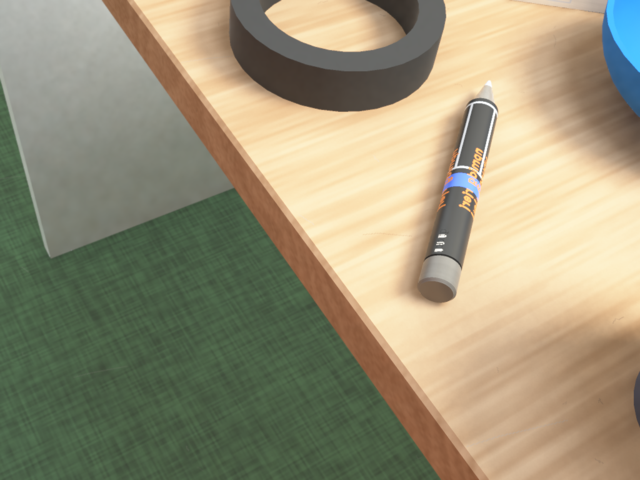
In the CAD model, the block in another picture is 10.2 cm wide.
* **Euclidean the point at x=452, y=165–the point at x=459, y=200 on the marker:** 2.3 cm
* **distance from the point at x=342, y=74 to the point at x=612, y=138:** 13.1 cm
